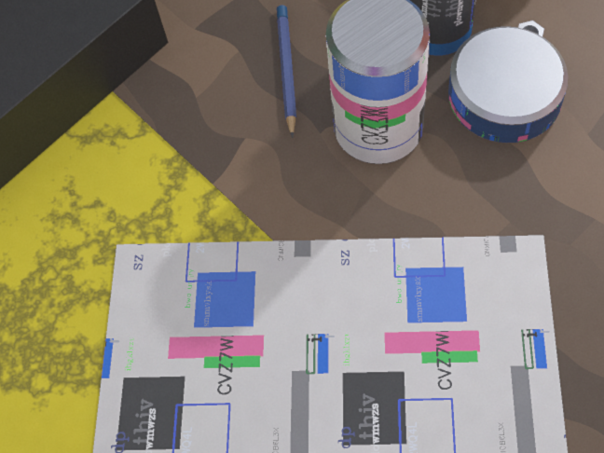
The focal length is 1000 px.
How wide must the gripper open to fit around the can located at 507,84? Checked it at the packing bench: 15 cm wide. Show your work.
Real span ~ 15.0 cm (your figure)
There's nothing to calculate: the width is 15.0 cm.
